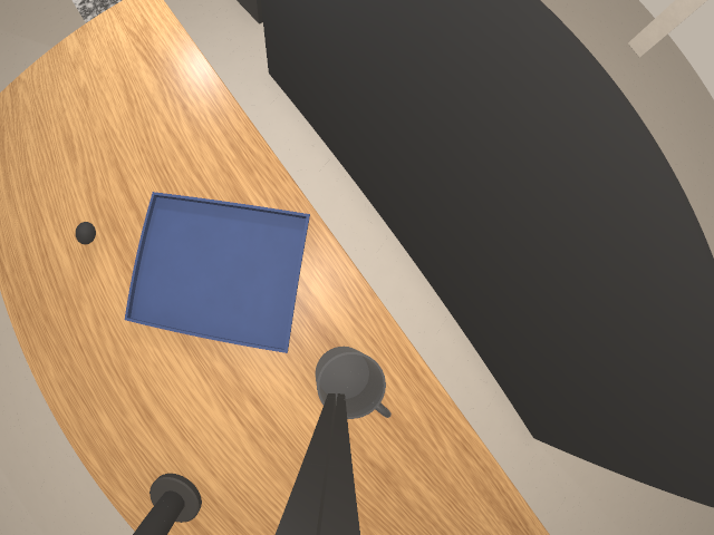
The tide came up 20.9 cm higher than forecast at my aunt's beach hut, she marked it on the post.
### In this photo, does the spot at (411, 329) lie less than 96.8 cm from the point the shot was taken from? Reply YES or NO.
NO

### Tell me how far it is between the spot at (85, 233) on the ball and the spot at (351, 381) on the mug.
50.8 cm

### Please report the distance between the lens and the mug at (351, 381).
52.7 cm.

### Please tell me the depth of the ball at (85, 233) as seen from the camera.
Close to 47.1 cm.

